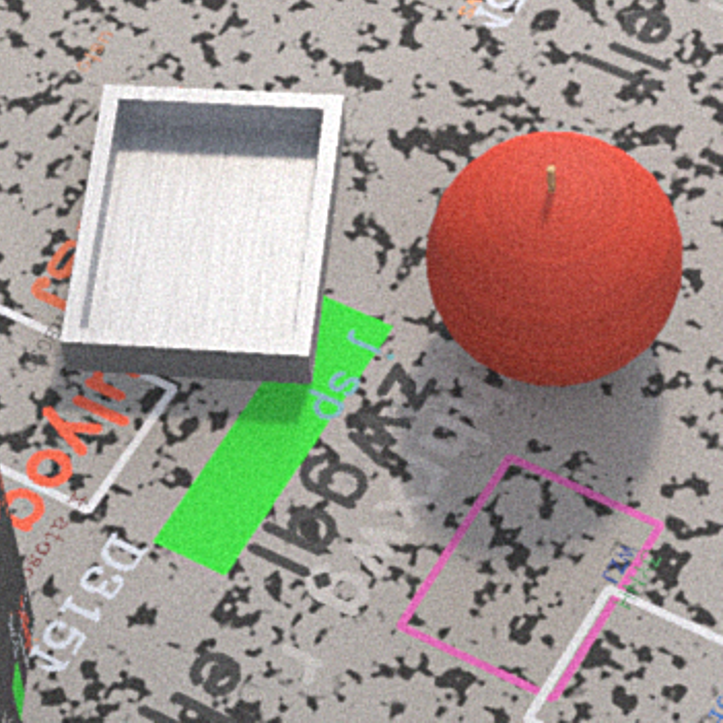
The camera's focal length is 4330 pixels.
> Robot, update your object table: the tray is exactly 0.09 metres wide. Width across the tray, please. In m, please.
0.09
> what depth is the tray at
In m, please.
1.57
